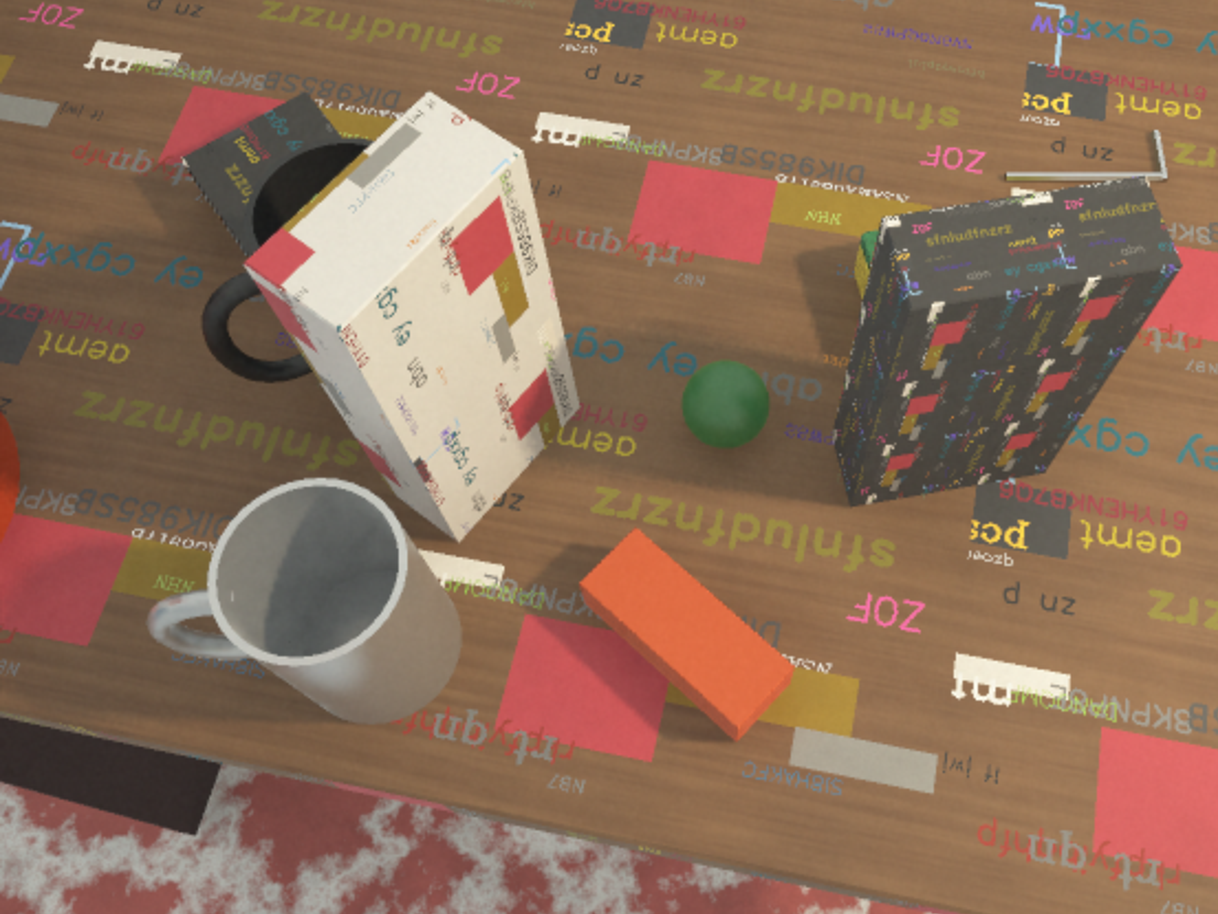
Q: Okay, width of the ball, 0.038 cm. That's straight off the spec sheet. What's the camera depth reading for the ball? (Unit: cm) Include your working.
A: 0.038 cm can't be right, so I'll go by the picture.
Actual size ≈ 3.8 cm
Edges: (683, 405), (769, 405)
Size in the image = 769 - 683 = 86 px
Focal length ≈ 1150 px
Depth = focal length * actual size / size in the image = 1150 * 3.8 / 86 = 50.8 cm
